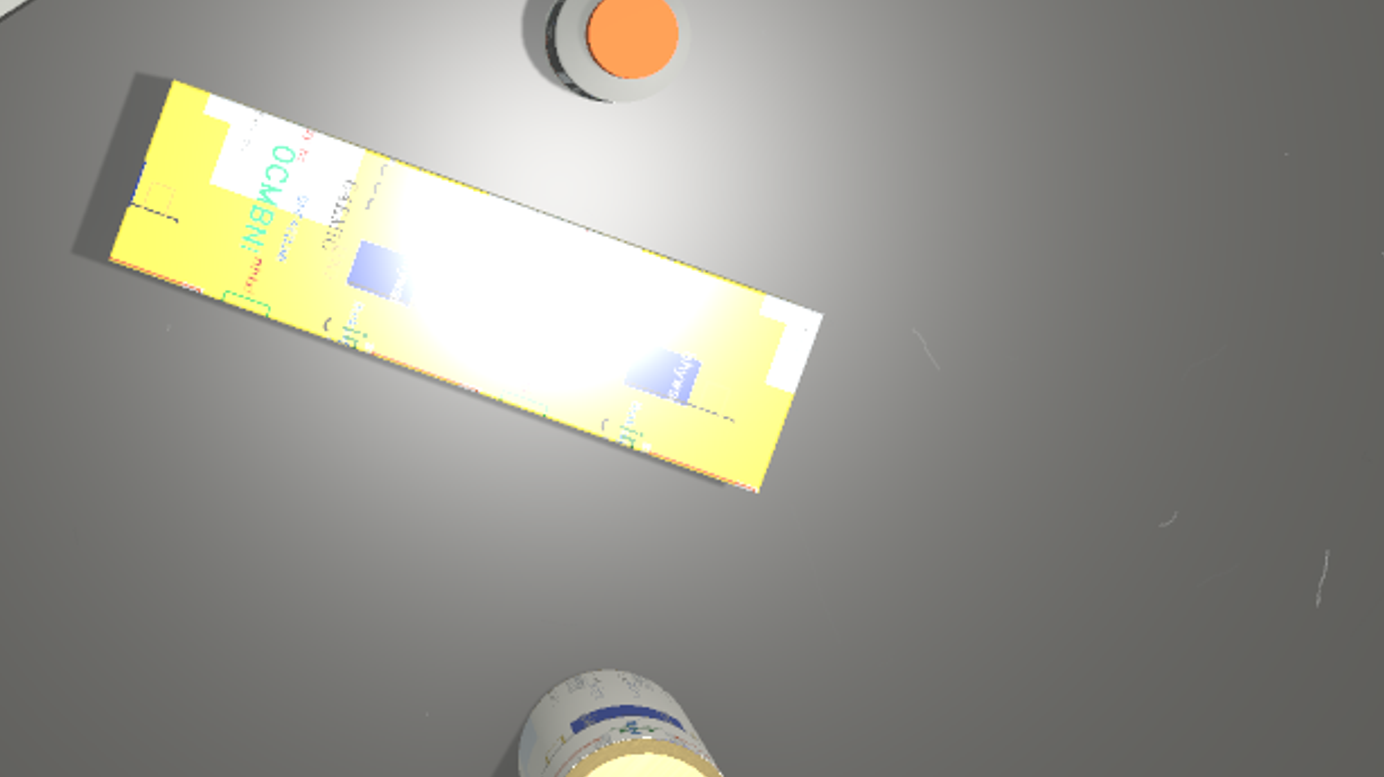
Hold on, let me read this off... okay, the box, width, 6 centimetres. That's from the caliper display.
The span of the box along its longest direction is 22 centimetres.
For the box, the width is 6 centimetres.
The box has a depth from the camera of 92 centimetres.
